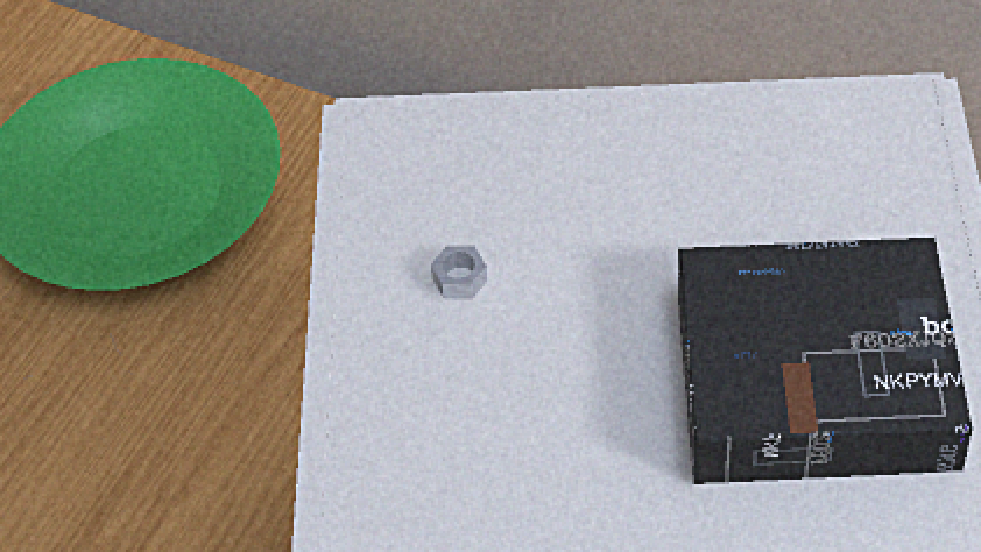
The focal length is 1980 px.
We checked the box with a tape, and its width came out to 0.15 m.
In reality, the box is 0.15 m wide.
